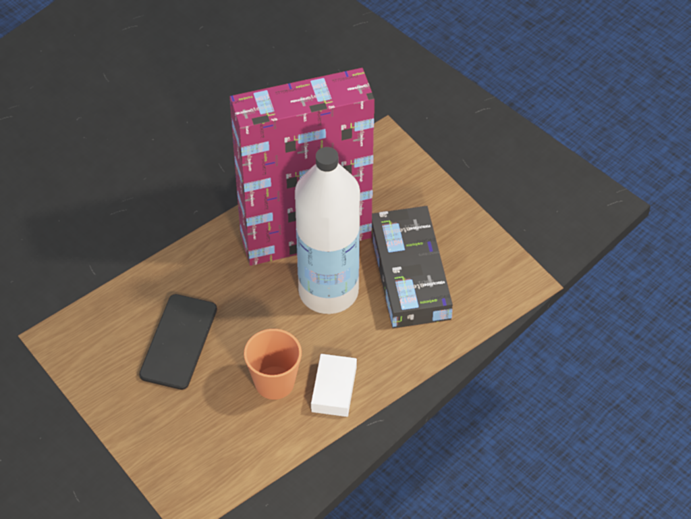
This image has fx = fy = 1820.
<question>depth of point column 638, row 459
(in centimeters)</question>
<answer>about 334 cm</answer>
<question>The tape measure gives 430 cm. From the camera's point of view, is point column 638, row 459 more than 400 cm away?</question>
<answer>yes</answer>
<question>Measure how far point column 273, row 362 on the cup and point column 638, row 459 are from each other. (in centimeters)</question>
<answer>about 130 cm</answer>
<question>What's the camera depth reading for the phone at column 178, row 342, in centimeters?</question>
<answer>about 337 cm</answer>
